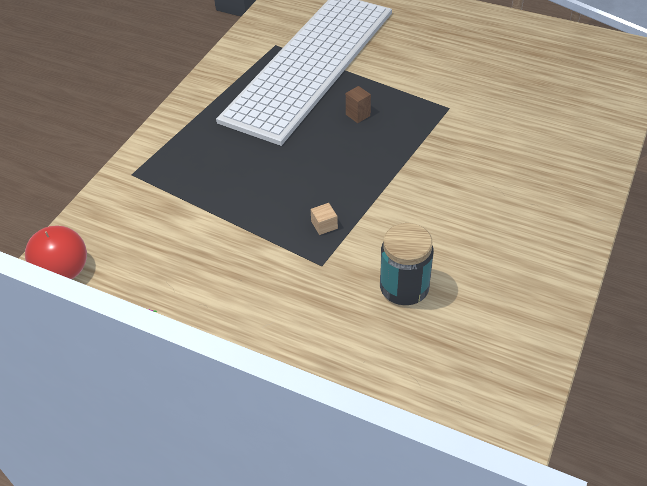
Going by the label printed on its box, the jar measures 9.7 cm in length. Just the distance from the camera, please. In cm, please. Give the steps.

True size ≈ 9.7 cm (from the question)
Opposite edges: (404, 304), (408, 223)
Apparent size = √((408 − 404)² + (304 − 223)²) = 81 px
Focal length ≈ 770 px
Depth = focal length × true size ÷ apparent size = 770 × 9.7 ÷ 81 = 92.2 cm
